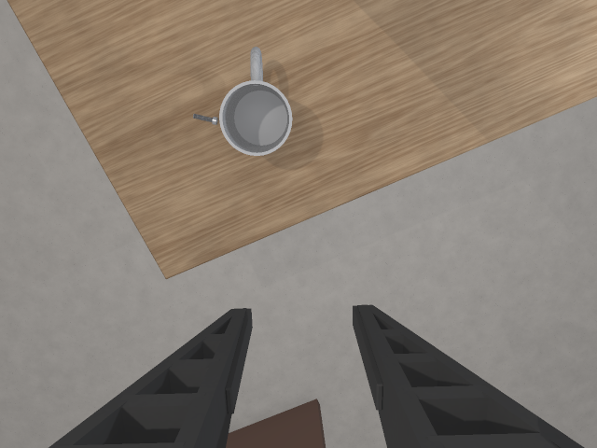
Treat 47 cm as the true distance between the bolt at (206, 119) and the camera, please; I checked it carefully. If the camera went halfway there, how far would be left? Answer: 23.5 cm.
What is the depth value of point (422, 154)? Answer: About 50 cm.
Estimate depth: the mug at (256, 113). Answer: About 47.4 cm.
